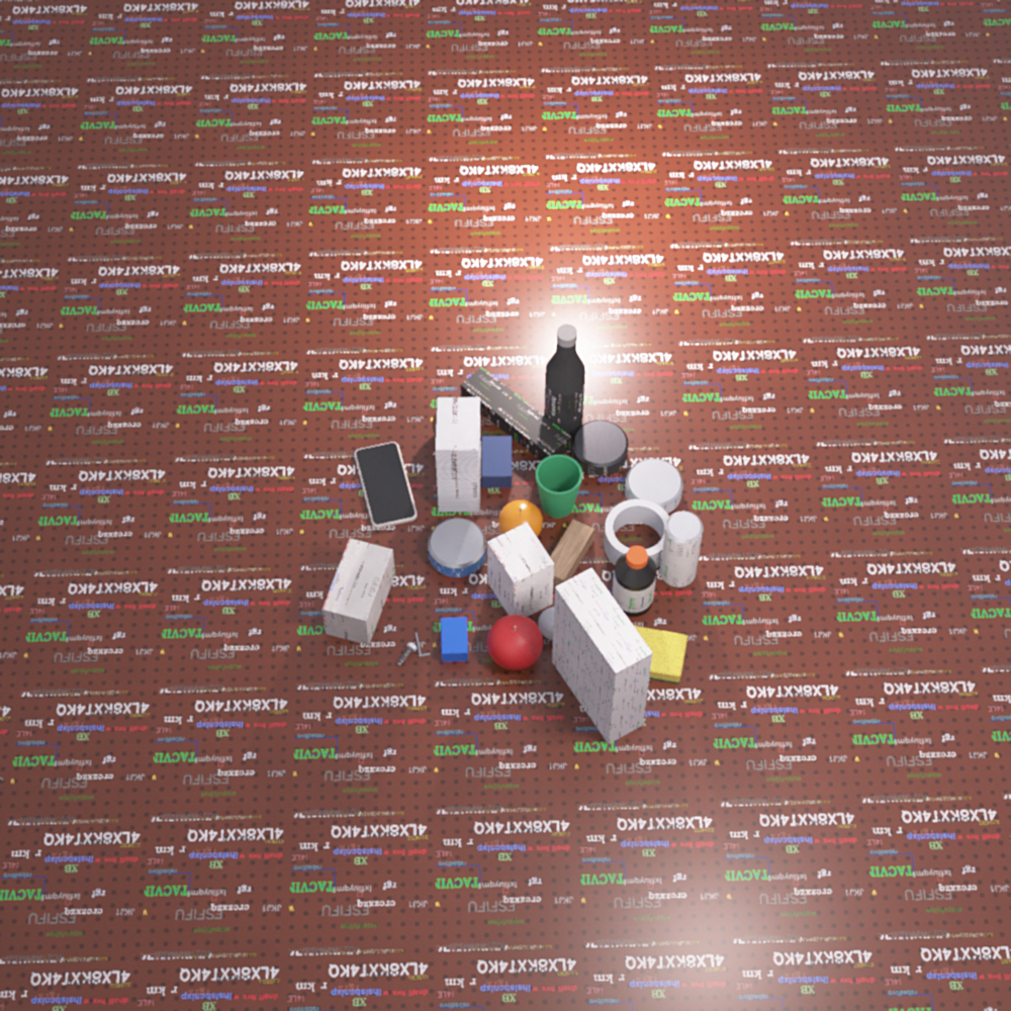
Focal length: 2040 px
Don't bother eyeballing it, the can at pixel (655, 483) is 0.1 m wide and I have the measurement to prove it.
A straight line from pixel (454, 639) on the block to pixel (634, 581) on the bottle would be 0.31 m long.
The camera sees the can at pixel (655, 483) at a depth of 3.54 m.
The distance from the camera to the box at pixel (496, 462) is 3.56 m.
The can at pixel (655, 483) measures 0.1 m across.
